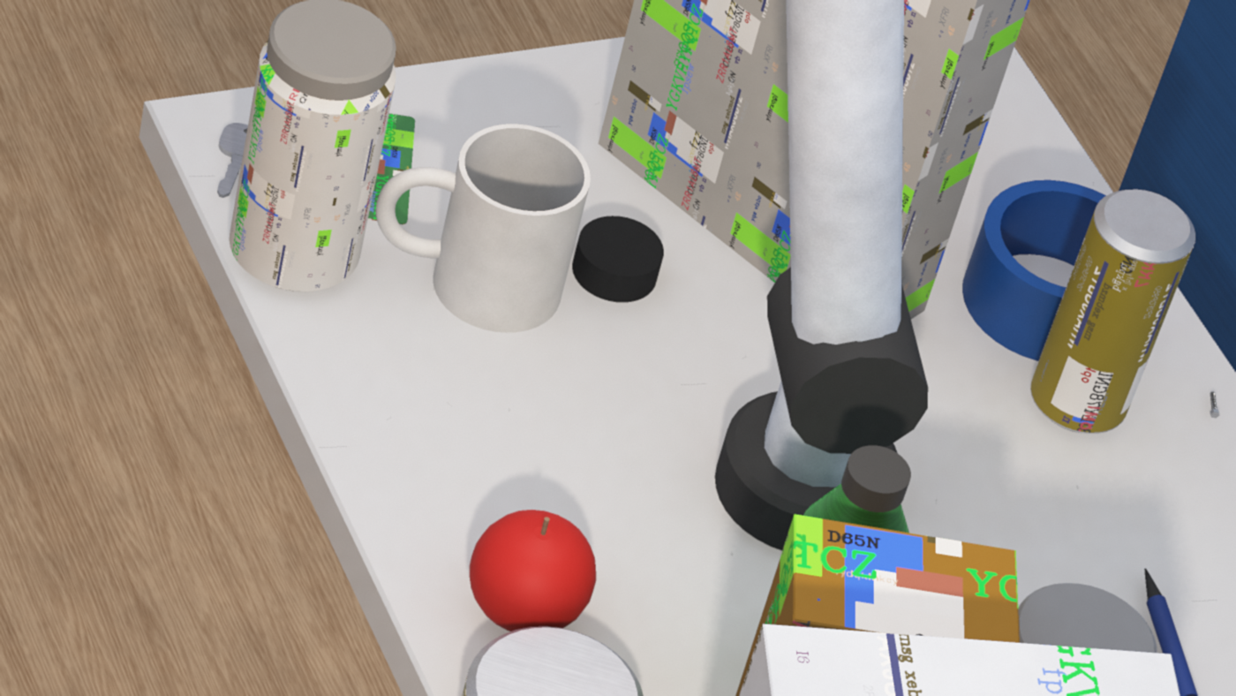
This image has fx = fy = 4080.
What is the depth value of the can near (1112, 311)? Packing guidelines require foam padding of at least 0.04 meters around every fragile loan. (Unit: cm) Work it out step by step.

True span: about 5.2 cm
Opposite edges: (1064, 293), (1159, 329)
Span in the image = sqrt((1159 - 1064)^2 + (329 - 293)^2) = 102 px
Depth = focal length * true span / span in the image = 4080 * 5.2 / 102 = 208.0 cm
